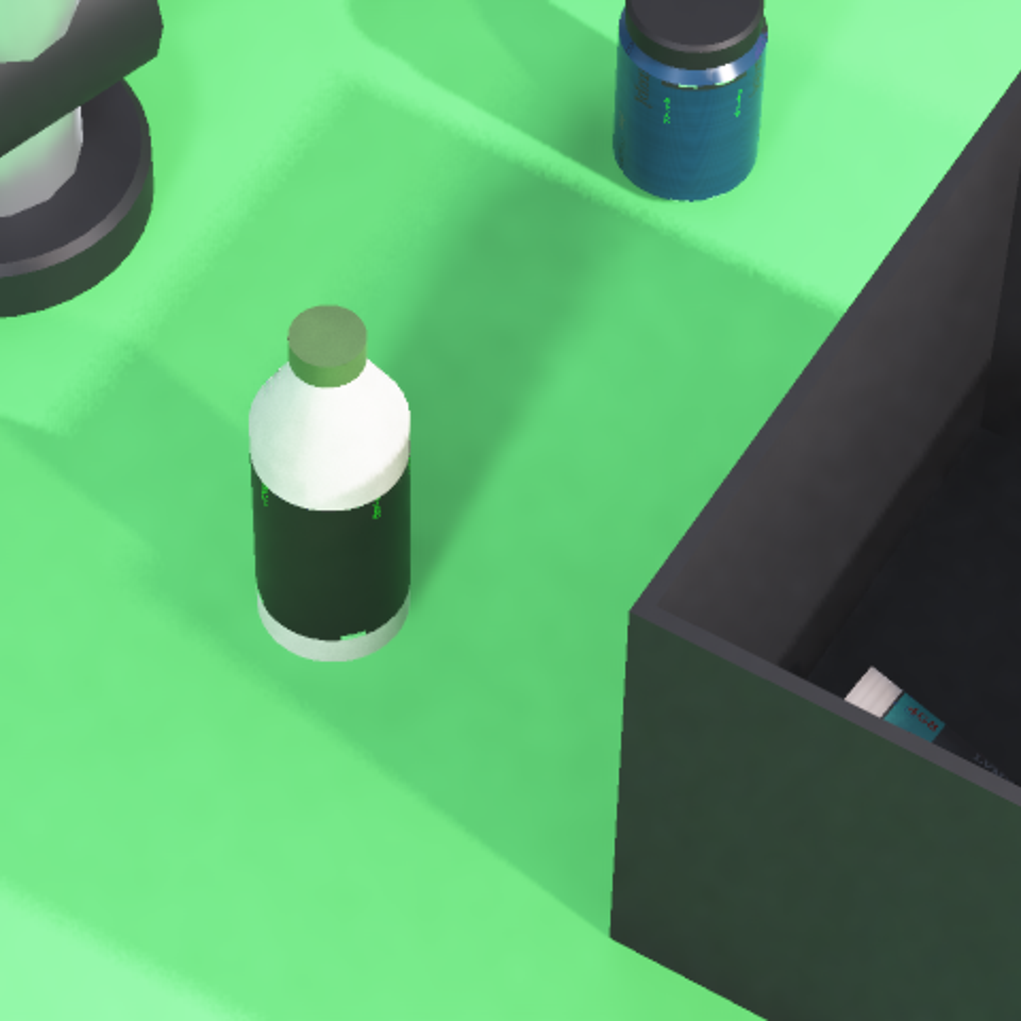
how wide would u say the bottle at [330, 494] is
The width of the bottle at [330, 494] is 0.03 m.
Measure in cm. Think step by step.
True size = 3.0 cm (as stated)
Answer: 3.0 cm
